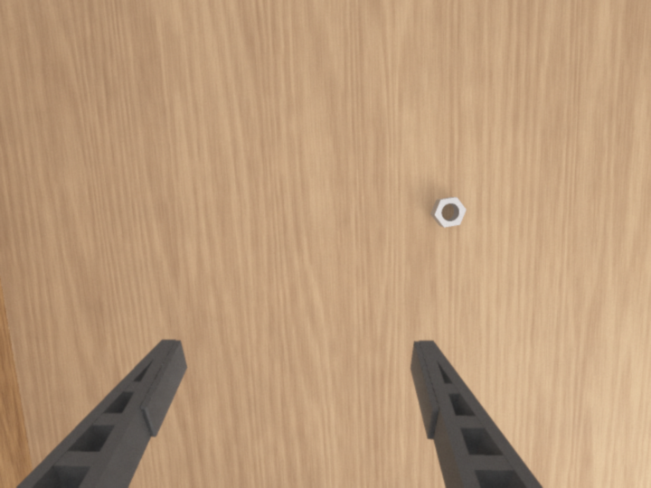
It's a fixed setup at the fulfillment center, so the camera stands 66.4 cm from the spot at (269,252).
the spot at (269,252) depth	66.4 cm.
